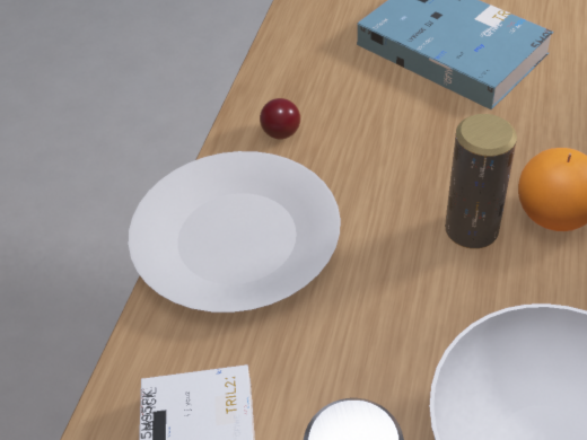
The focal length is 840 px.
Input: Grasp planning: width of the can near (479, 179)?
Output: 51 millimeters
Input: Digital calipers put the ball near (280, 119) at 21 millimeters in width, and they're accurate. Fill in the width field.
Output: 21 millimeters
